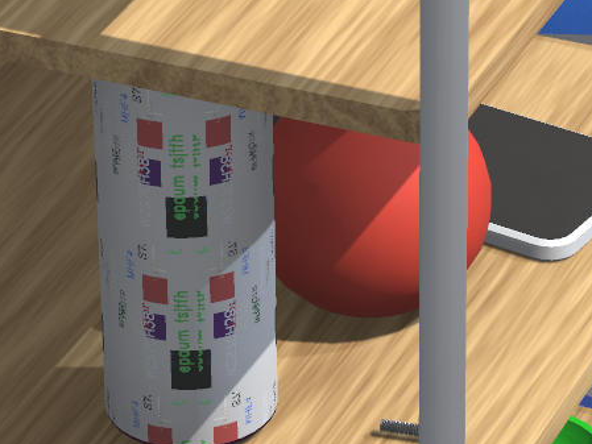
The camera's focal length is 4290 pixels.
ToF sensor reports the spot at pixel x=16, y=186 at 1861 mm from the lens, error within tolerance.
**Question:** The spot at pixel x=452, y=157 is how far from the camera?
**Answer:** about 1504 mm

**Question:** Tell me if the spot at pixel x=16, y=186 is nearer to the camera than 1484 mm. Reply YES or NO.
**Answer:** NO

